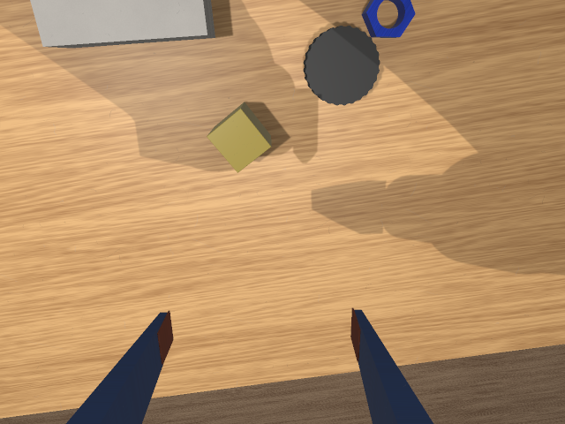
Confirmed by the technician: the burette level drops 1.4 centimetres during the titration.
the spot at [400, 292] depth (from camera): 39.9 centimetres.
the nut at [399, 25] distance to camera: 29 centimetres.
